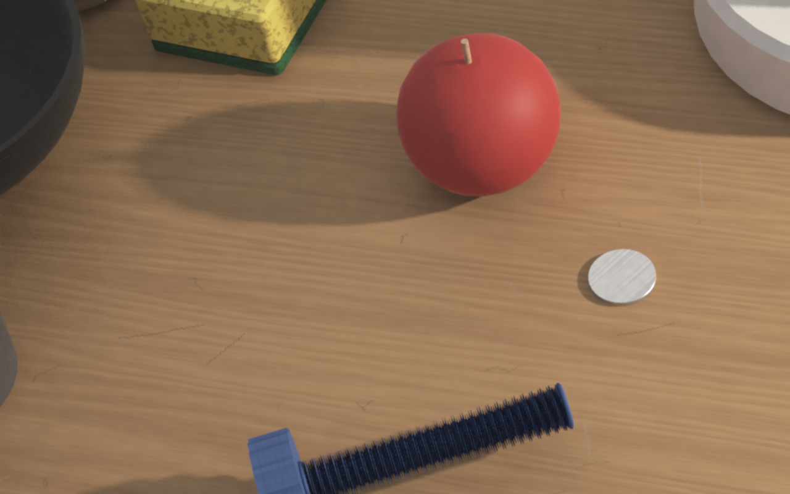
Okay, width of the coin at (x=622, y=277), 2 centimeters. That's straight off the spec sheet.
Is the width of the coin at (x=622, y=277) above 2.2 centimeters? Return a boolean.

False

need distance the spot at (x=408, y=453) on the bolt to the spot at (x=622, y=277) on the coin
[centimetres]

9.2 centimeters

